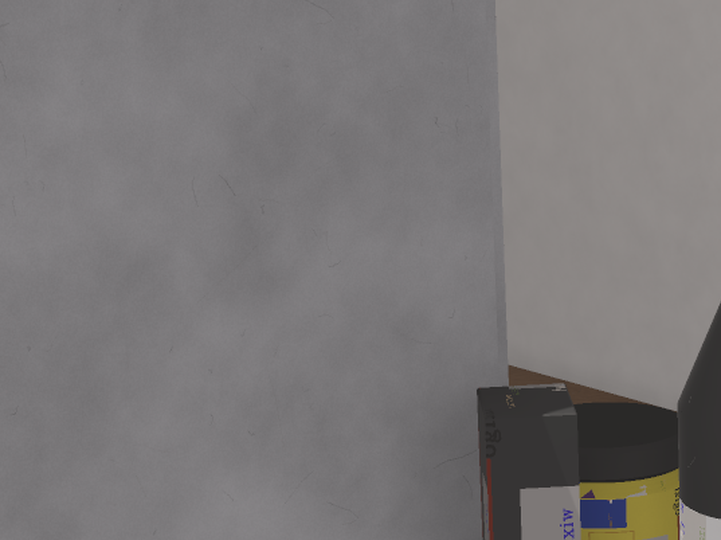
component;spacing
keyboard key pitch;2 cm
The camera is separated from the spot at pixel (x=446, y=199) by 117 cm.
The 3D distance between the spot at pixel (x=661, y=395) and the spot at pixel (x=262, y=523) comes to 362 cm.
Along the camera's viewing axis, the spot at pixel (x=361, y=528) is 117 cm out.
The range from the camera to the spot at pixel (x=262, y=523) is 114 cm.
